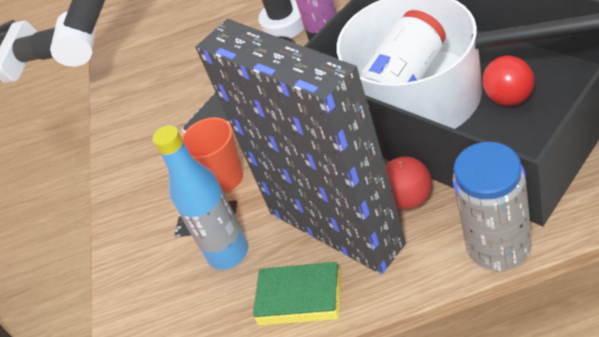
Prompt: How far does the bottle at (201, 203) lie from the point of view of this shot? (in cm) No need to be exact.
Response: 95 cm

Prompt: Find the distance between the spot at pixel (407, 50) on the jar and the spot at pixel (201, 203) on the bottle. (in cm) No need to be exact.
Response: 36 cm

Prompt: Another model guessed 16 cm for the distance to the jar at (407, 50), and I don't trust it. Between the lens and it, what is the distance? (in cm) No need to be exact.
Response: 110 cm

